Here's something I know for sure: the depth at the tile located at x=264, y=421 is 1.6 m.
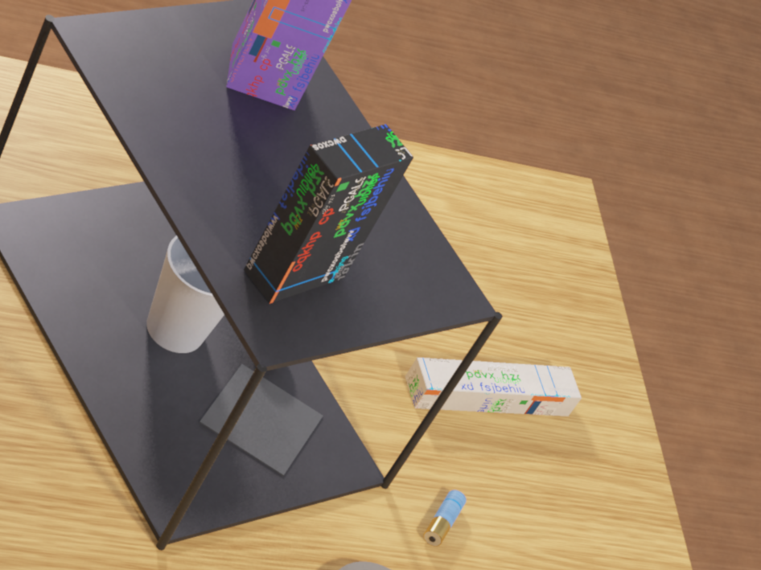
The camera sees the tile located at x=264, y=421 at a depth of 1.6 m.
